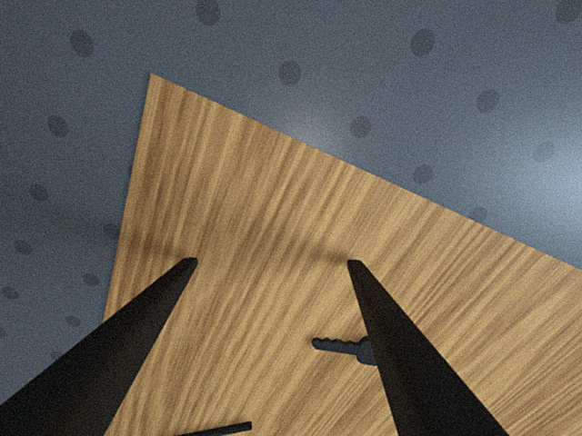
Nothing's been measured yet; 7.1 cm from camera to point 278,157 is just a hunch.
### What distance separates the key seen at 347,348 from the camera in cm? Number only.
15.1

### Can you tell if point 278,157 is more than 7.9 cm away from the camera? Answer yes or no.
yes

